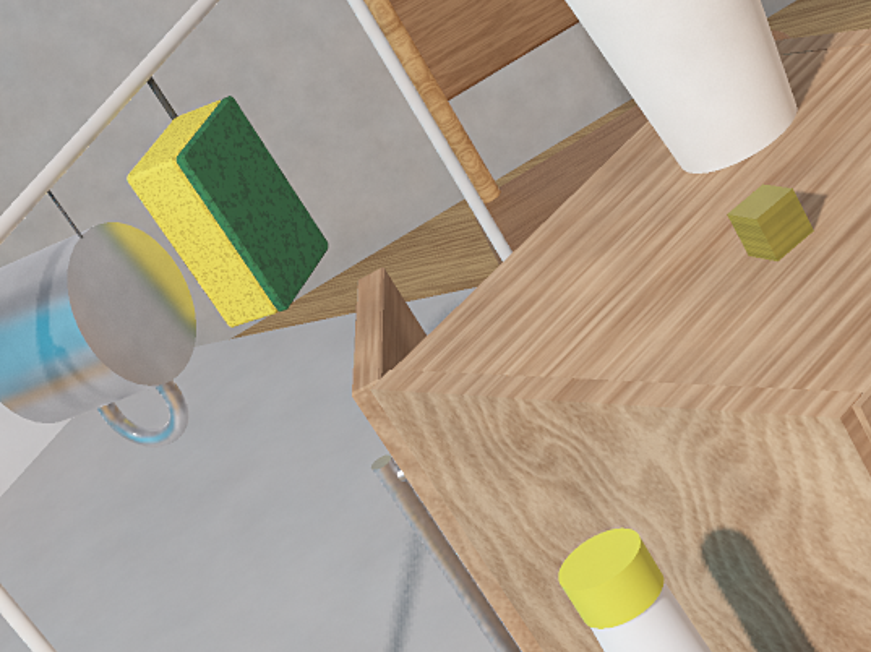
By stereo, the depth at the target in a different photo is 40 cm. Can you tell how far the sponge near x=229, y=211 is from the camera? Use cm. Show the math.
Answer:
Physical span: about 7.2 cm
Opposite edges: (176, 252), (284, 176)
Span in pixels = sqrt((284 - 176)^2 + (252 - 176)^2) = 132 px
Focal length: about 2120 px
Distance = focal length * physical span / span in pixels = 2120 * 7.2 / 132 = 115.6 cm
